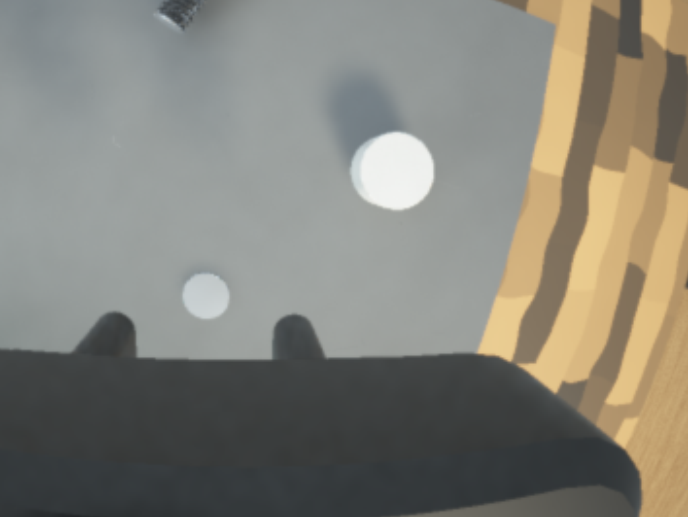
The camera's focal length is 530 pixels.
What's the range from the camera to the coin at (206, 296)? 21.8 cm.
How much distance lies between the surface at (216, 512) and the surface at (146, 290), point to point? 18.8 cm.
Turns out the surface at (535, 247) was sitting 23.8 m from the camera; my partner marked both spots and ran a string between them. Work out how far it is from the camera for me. 23.8 m can't be right. It looks like about 23.8 cm.
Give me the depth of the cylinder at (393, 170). 19.8 cm.
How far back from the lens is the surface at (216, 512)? 4.3 cm.
